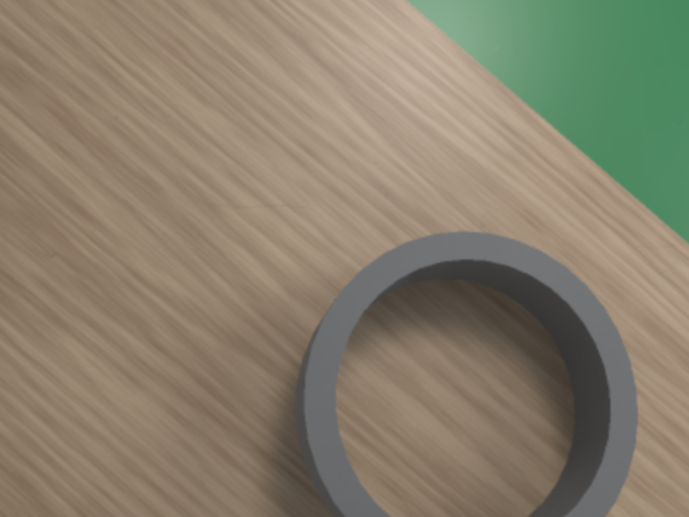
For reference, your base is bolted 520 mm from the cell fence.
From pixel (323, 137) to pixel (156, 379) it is 87 mm.
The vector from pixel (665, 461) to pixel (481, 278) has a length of 79 mm.
